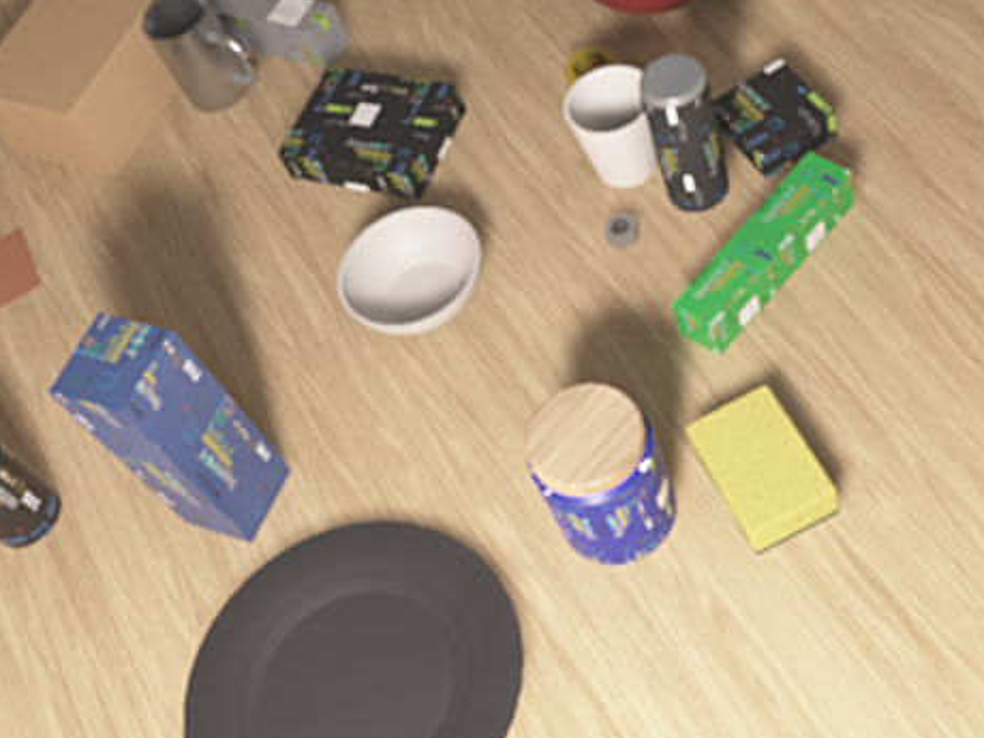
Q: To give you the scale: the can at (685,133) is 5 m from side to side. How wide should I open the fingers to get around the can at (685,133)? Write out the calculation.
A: 5 m can't be right, so I'll go by the picture.
Depth ~ 108.9 cm
Edge pixels: (654, 142), (716, 126)
Size in the image = sqrt((716 - 654)**2 + (142 - 126)**2) = 64 px
Focal length ~ 1400 px
Actual size = depth * size in the image / focal length = 108.9 * 64 / 1400 = 5.0 cm
